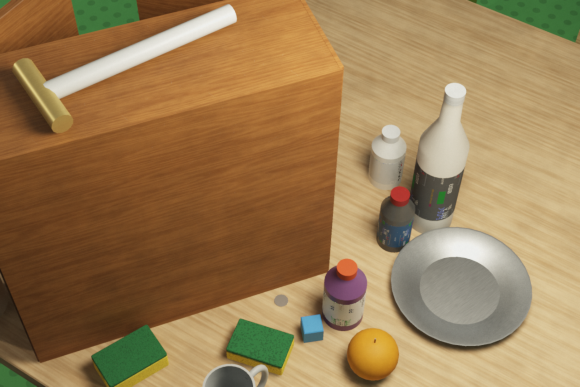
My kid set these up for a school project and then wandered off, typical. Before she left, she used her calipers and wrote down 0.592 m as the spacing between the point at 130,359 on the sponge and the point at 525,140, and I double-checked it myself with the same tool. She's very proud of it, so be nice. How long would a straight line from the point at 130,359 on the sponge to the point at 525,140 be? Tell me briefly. 0.592 m
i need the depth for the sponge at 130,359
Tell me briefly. The depth is 1.016 m.
